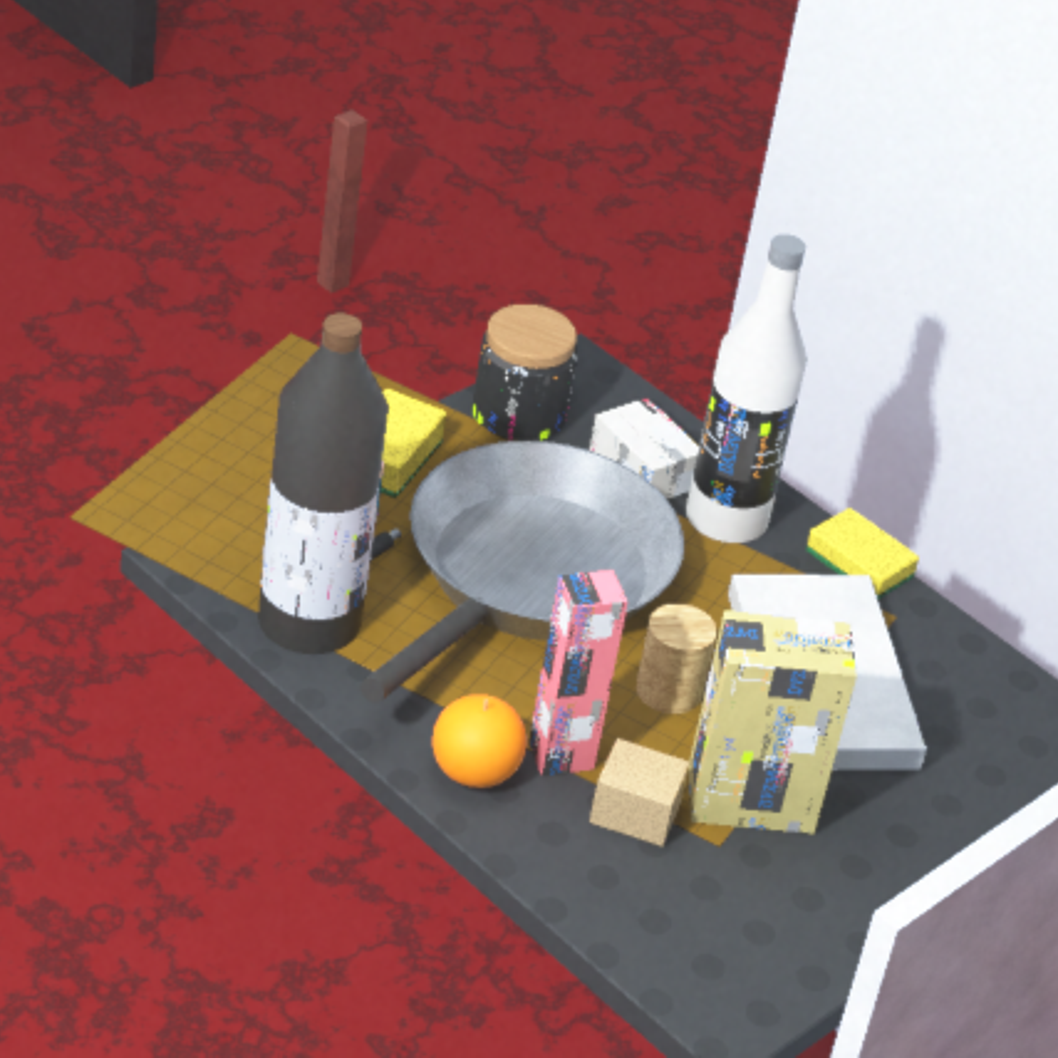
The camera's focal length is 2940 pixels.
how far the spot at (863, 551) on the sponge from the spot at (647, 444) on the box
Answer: 0.22 metres
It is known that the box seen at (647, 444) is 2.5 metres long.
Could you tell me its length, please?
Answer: That 2.5 metres doesn't fit this picture. I'd estimate 0.1 metres.
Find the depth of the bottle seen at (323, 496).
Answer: 2.35 metres
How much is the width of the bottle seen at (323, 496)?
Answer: 0.09 metres
